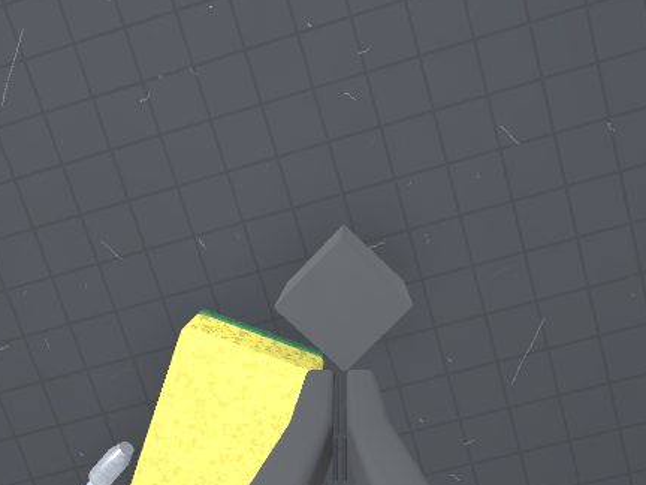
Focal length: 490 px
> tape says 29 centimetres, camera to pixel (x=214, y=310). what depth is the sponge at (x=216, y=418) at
Roughly 26.5 centimetres.
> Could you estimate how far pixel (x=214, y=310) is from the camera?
29 centimetres.
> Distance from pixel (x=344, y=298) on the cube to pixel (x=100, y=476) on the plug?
Roughly 18.9 centimetres.
